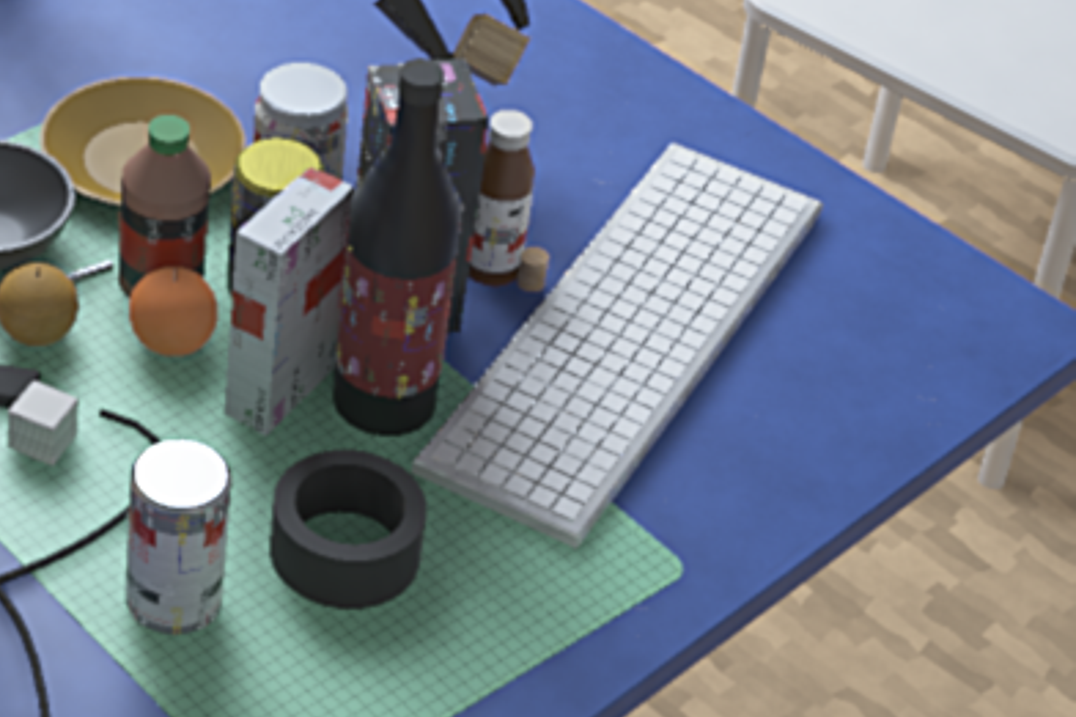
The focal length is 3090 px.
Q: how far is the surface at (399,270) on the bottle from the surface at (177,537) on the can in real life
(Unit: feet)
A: About 0.8 ft
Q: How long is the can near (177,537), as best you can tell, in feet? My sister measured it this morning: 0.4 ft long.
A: 0.4 ft
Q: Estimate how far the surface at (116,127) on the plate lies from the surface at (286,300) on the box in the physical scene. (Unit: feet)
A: About 1.1 ft
